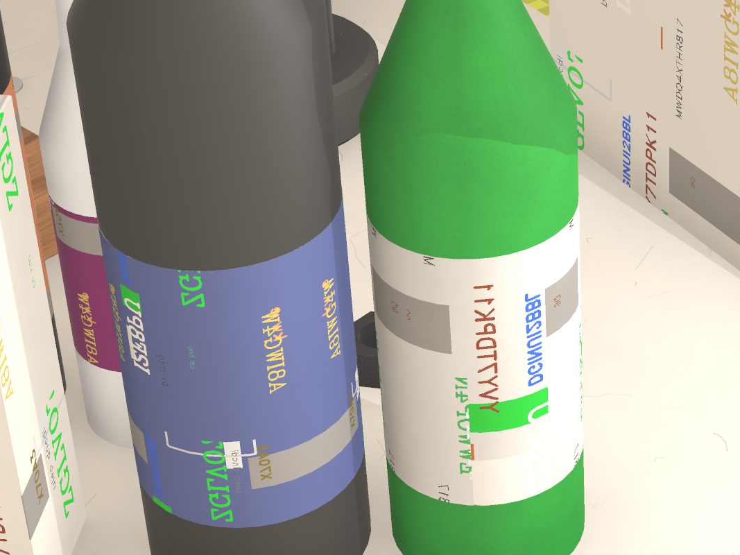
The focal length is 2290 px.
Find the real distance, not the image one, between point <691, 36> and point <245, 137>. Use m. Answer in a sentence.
Measured point to point, point <691, 36> and point <245, 137> are 0.312 metres apart.
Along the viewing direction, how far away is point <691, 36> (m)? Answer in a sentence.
The distance between the lens and point <691, 36> is 1.005 metres.
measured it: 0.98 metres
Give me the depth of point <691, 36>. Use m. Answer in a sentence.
Measured from the camera, point <691, 36> is 0.98 metres away.
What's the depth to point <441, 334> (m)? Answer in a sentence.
Along the camera's viewing axis, point <441, 334> is 0.789 metres out.
